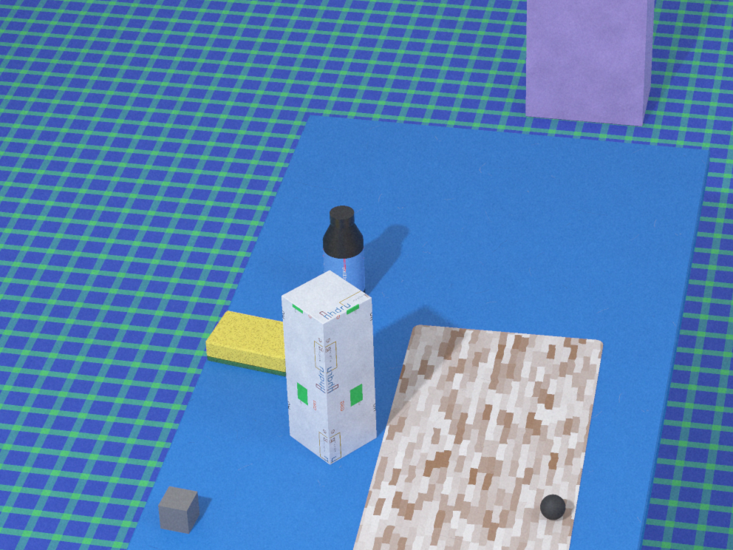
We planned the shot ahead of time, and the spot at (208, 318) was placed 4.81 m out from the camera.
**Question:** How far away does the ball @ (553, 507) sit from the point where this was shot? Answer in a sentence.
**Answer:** The ball @ (553, 507) has a depth from the camera of 3.2 m.

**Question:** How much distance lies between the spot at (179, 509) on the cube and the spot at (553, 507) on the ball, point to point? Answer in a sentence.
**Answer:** The segment joining the spot at (179, 509) on the cube and the spot at (553, 507) on the ball has a length of 0.48 m.

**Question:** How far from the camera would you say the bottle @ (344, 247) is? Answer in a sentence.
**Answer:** Relative to the camera, the bottle @ (344, 247) sits at a depth of 3.55 m.

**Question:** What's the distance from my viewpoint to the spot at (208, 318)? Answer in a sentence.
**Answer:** The spot at (208, 318) has a depth from the camera of 4.81 m.

